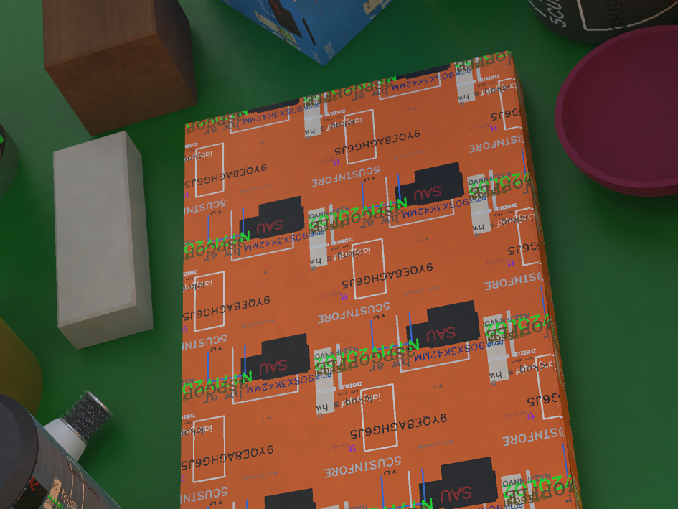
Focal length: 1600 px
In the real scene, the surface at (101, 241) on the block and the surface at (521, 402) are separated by 8.5 in, point to point.
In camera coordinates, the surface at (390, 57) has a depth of 29.7 in.
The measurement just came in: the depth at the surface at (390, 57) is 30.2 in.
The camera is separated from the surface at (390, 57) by 30.2 in.
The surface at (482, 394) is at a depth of 24.5 in.
